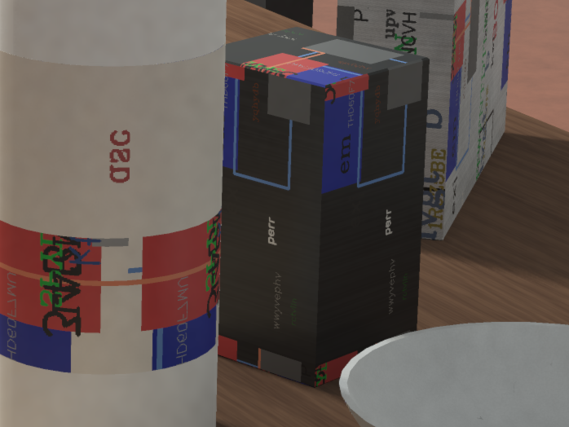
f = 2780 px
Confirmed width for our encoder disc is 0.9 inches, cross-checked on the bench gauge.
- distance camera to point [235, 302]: 44.6 inches
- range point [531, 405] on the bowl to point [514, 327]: 1.3 inches
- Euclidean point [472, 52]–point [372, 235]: 9.4 inches
